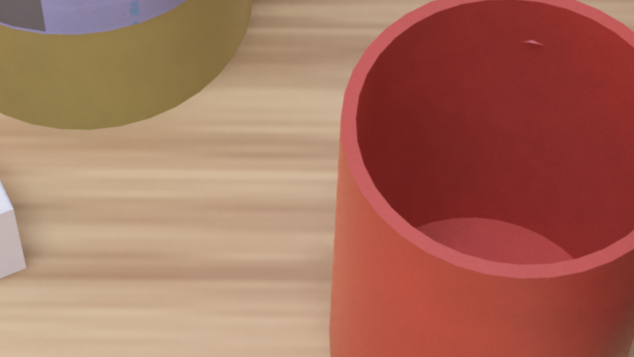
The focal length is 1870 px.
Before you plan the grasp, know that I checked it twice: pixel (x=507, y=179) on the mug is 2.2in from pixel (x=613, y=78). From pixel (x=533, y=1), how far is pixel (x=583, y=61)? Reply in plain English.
It comes to 0.8in.
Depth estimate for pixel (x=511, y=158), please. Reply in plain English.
The camera is 17in from pixel (x=511, y=158).
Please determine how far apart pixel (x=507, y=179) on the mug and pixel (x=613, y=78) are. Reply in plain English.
It's 2.2in.
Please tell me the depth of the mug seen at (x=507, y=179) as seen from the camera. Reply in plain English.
The depth is 17.3in.
